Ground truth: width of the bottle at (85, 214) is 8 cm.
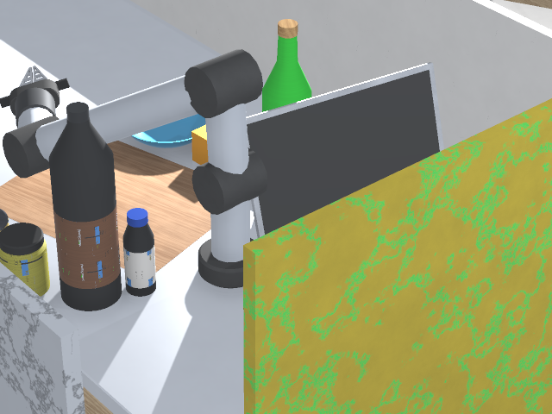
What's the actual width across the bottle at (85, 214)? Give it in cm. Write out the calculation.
True size = 8.0 cm (as stated)
So the width is 8.0 cm.
